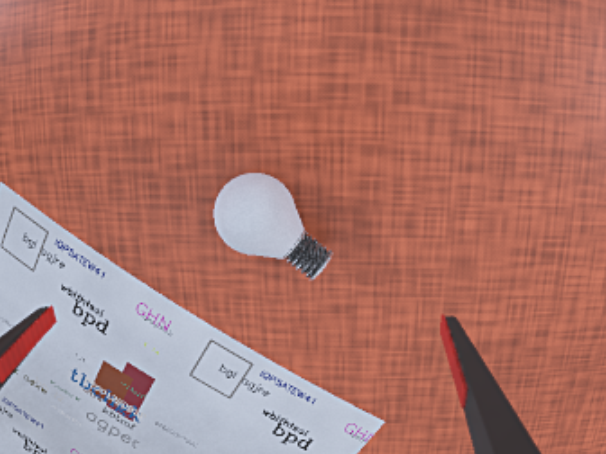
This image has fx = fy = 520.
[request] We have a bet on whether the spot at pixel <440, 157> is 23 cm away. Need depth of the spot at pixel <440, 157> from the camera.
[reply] 19.3 cm
